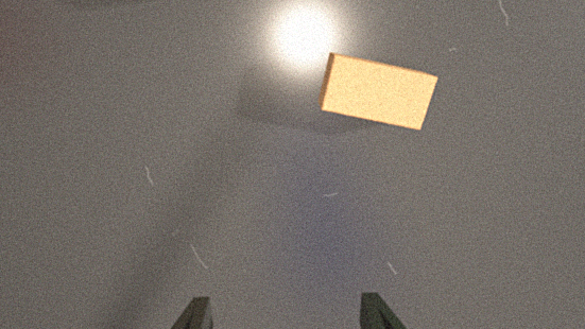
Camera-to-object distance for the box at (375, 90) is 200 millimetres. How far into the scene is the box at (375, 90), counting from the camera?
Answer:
200 millimetres
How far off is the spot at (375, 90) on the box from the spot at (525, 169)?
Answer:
117 millimetres
